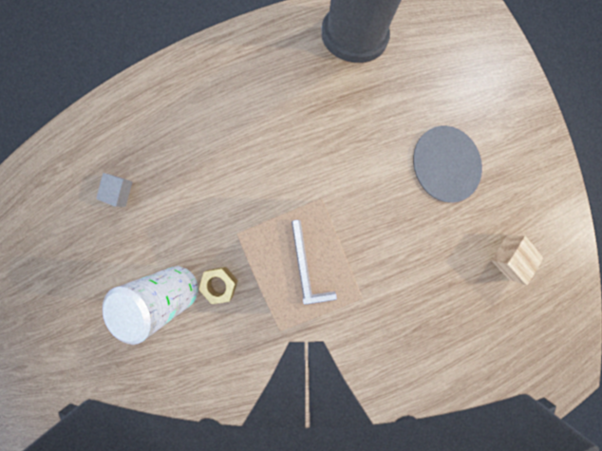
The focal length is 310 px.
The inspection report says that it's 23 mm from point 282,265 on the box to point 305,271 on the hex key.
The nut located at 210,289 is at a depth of 338 mm.
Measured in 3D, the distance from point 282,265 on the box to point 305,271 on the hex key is 23 mm.
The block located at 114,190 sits 325 mm from the camera.
